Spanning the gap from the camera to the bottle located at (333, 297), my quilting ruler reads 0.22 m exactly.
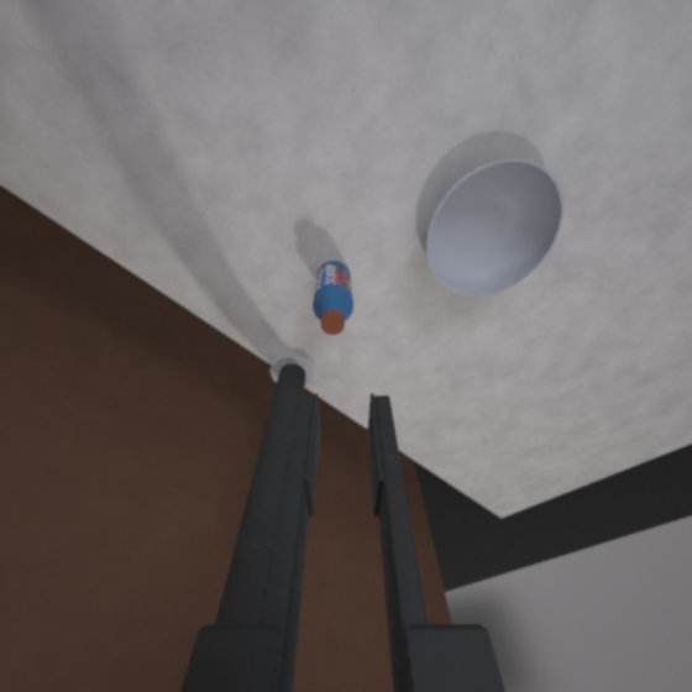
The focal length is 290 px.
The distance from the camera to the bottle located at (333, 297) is 0.22 m.
